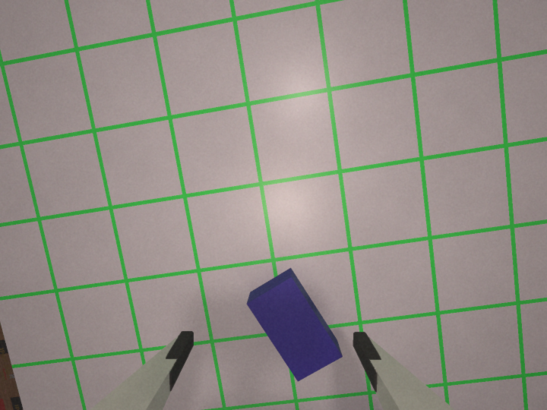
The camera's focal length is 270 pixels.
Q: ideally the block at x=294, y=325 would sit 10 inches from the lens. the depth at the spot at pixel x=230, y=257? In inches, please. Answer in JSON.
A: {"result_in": 8}
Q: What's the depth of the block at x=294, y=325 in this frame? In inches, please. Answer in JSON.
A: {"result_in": 7}
